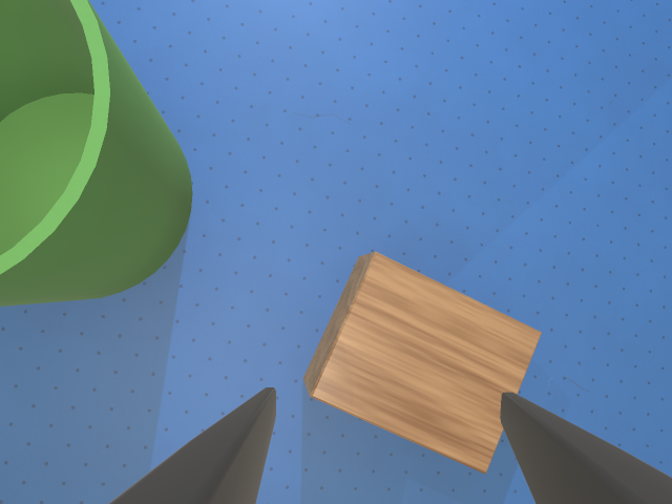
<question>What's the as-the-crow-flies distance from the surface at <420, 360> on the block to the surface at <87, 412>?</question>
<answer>approximately 5.2 inches</answer>
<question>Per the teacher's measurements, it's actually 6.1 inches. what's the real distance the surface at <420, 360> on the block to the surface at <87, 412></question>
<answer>6.1 inches</answer>
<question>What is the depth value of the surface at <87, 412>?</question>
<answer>approximately 8.6 inches</answer>
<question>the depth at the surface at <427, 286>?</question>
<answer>approximately 8.1 inches</answer>
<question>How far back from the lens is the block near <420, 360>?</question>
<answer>approximately 8 inches</answer>
